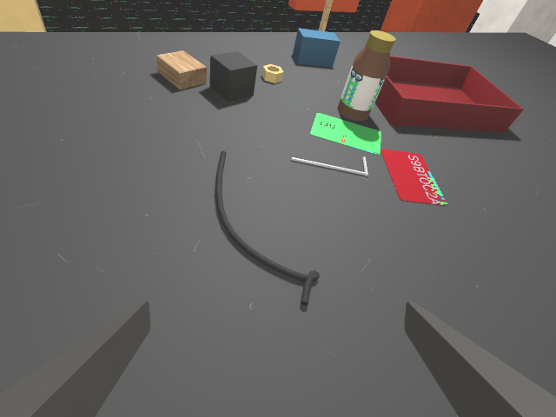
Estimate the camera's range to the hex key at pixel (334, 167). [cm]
33.9
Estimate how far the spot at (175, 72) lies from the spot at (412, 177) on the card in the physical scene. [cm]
30
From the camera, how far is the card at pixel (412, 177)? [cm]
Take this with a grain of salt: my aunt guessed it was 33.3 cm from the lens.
35.5
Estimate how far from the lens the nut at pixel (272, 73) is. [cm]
43.8
